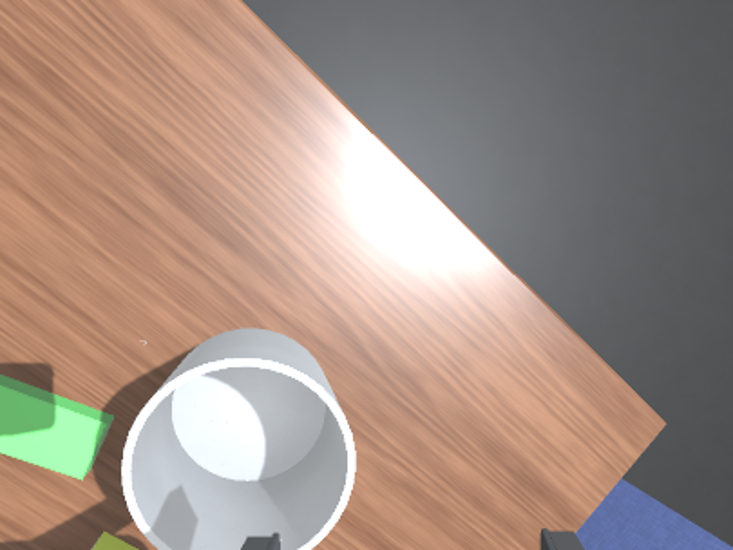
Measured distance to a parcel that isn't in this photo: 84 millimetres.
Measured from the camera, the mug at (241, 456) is 282 millimetres away.
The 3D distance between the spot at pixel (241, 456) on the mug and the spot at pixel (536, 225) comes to 1079 millimetres.
